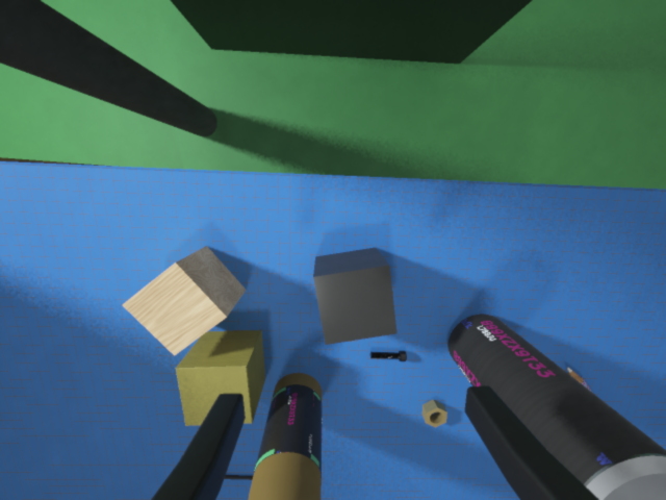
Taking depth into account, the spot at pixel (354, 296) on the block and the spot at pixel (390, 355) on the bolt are 9.4cm apart.
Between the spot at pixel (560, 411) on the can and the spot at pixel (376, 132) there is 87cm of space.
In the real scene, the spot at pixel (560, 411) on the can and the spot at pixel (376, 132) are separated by 87cm, point to point.
